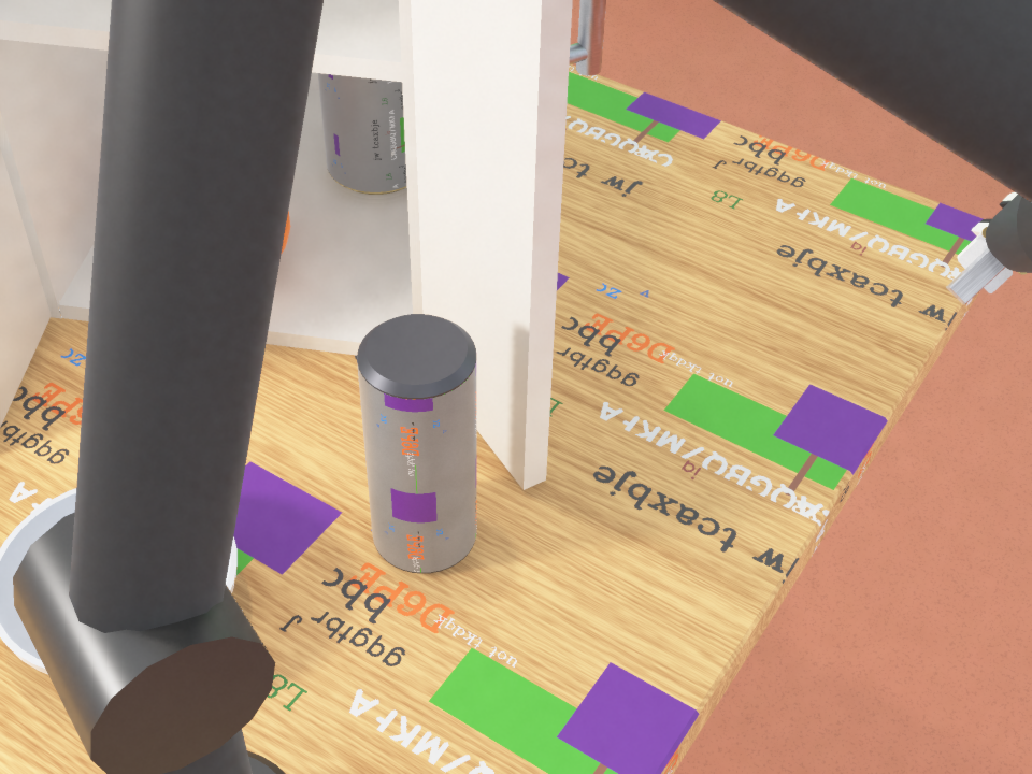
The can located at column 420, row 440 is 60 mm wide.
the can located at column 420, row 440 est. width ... 60 mm.
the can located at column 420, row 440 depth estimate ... 713 mm.
